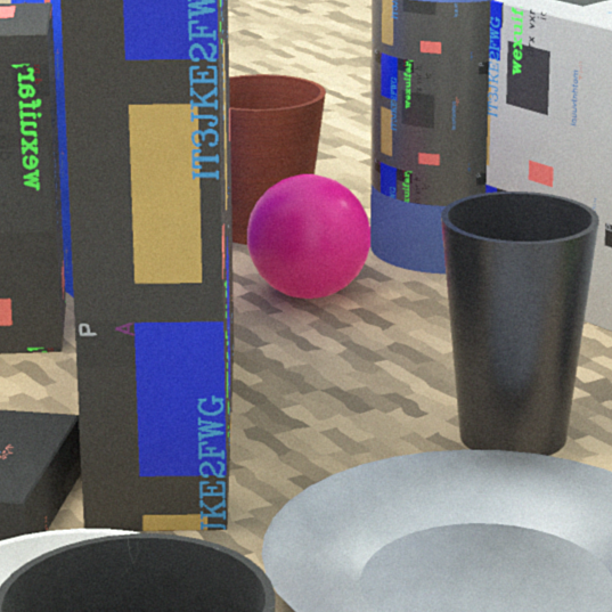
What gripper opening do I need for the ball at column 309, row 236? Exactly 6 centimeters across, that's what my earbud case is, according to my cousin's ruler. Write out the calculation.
Distance ~ 111.5 cm
Edge pixels: (247, 236), (369, 236)
Size in pixels = 369 - 247 = 122 px
Focal length ~ 2100 px
True size = distance * size in pixels / focal length = 111.5 * 122 / 2100 = 6.5 cm
